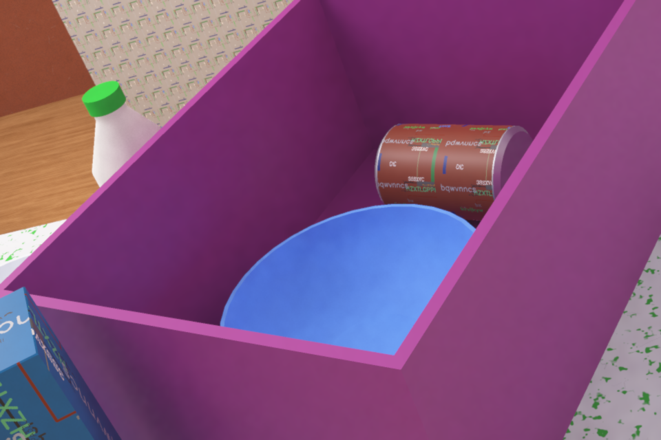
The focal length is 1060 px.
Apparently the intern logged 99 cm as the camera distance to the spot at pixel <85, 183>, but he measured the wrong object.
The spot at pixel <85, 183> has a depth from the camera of 307.9 cm.
